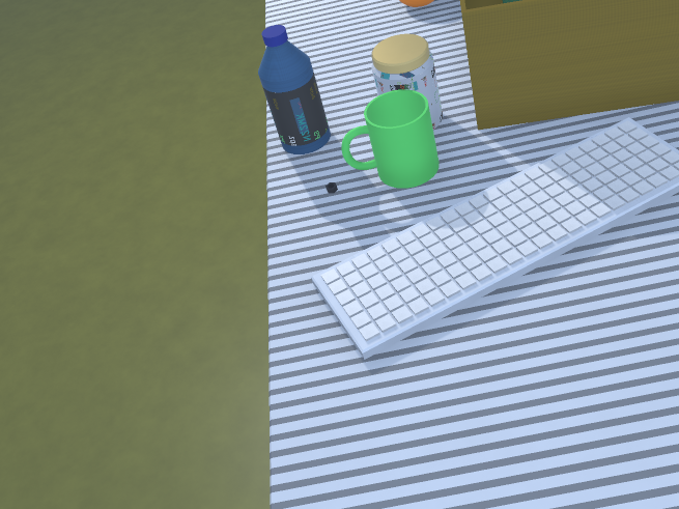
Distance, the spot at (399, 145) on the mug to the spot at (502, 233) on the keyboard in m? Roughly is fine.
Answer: 0.16
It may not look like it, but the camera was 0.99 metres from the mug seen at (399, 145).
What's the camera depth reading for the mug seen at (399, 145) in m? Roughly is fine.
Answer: 0.99
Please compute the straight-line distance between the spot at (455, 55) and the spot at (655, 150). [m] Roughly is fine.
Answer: 0.37
